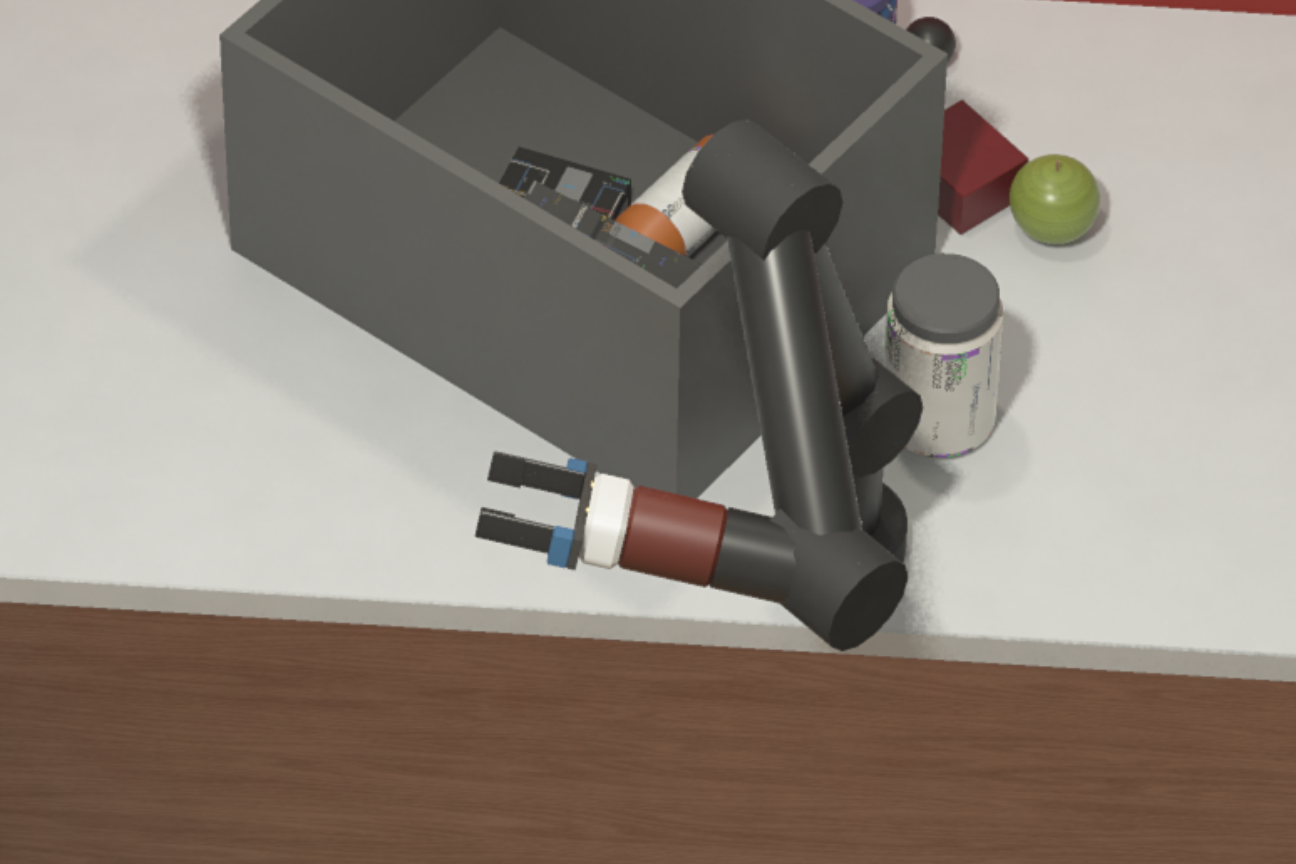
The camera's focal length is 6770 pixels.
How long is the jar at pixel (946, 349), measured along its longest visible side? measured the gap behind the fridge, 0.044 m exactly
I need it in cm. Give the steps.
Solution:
Depth ≈ 468.0 cm
Opposite edges: (936, 456), (948, 254)
Span in the image = sqrt((948 - 936)^2 + (456 - 254)^2) = 202 px
True span = depth * span in the image / focal length = 468.0 * 202 / 6770 = 14.0 cm
